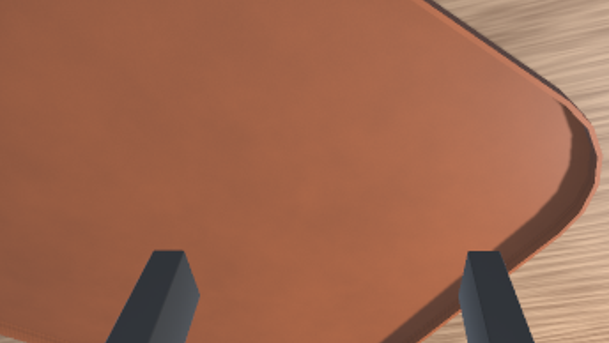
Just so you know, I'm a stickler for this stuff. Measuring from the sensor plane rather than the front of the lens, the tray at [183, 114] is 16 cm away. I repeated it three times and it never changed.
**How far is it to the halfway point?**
8 cm.

